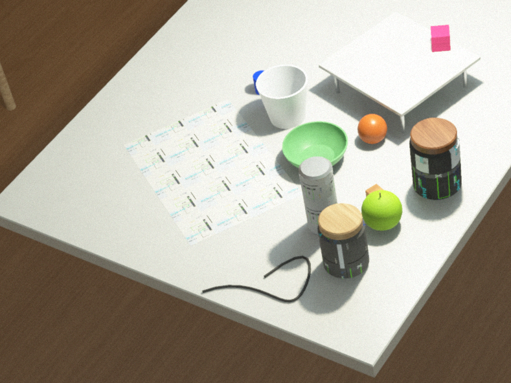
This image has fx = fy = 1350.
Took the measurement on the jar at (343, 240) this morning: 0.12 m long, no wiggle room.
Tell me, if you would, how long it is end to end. Based on your figure, 0.12 m.
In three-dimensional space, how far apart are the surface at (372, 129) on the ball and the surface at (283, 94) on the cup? 0.21 m
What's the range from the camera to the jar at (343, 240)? 2.09 m.
